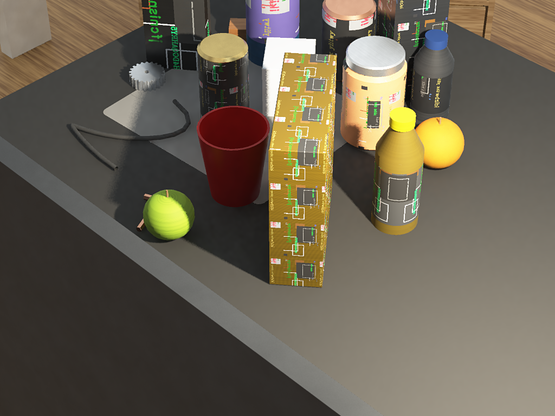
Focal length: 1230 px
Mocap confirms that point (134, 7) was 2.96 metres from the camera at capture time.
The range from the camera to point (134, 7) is 2.96 metres.
